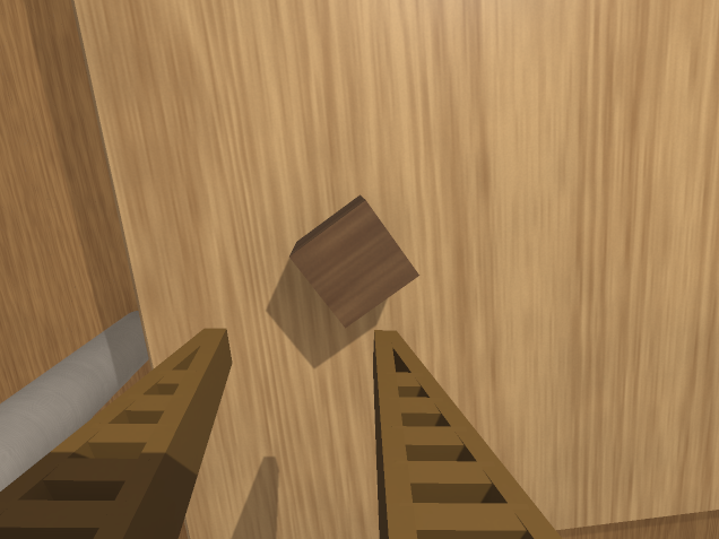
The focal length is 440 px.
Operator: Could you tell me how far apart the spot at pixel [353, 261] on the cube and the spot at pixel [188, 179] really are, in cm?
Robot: 7.1
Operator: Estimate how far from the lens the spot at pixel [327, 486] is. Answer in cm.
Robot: 19.3
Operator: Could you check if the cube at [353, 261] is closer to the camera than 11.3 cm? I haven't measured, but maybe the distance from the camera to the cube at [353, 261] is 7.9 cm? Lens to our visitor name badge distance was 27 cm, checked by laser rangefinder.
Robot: no
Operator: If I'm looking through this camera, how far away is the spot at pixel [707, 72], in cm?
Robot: 16.3
